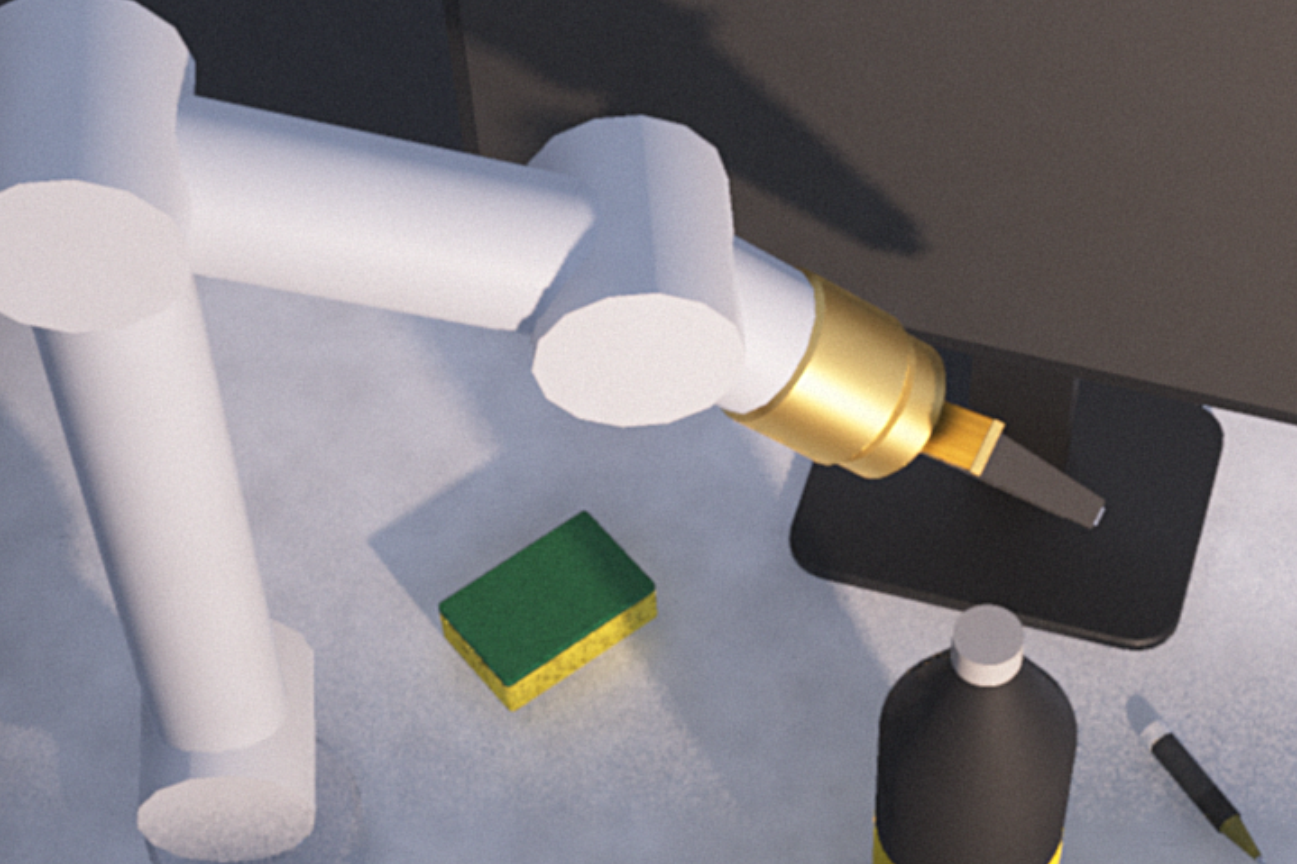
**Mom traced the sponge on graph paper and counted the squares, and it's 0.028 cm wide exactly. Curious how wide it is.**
0.028 cm can't be right. It looks like about 7 cm.

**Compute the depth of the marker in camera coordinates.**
Around 152 cm

